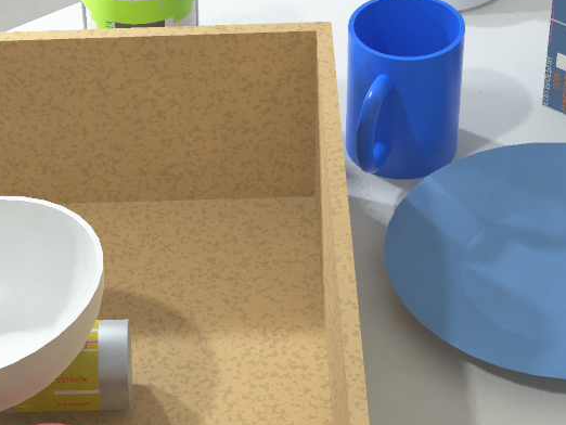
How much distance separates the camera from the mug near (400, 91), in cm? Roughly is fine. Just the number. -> 118
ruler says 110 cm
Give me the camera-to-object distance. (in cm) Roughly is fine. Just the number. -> 110
